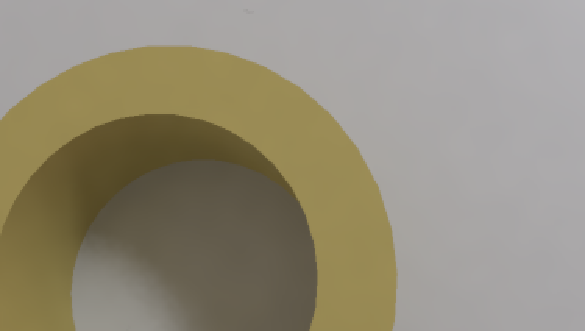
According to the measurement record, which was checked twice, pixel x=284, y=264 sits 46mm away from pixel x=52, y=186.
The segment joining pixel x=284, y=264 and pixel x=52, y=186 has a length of 46mm.
